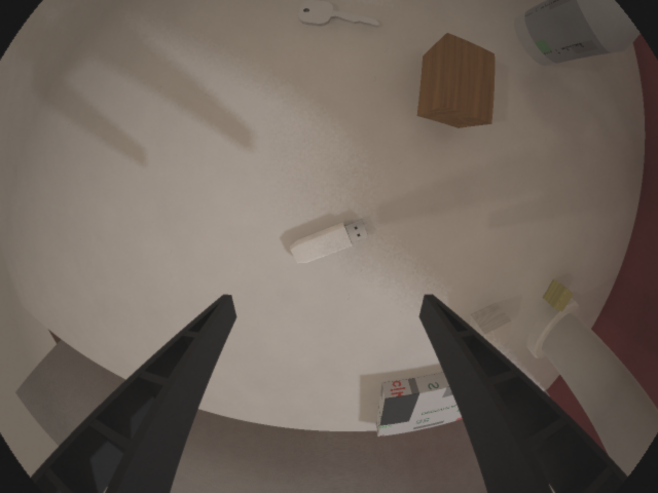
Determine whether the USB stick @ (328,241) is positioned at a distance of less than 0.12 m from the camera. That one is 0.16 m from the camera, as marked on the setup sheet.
Nope
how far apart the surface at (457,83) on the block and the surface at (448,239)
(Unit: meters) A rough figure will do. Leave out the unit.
0.11
